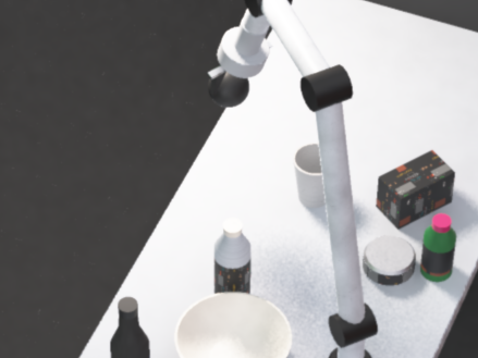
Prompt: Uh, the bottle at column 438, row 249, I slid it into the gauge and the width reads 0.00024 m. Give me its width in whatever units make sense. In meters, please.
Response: About 0.05 m, going by the photo. Is 0.00024 m a typo?

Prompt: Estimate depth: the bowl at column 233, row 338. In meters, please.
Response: 3.45 m

